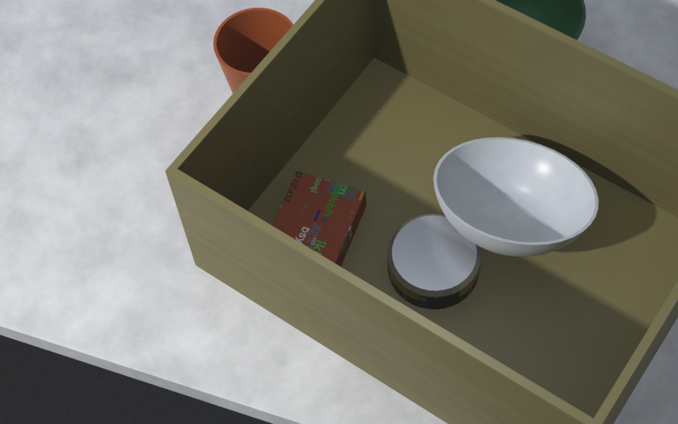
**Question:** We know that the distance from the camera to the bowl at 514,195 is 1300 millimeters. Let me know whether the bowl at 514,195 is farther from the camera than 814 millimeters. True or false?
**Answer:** true

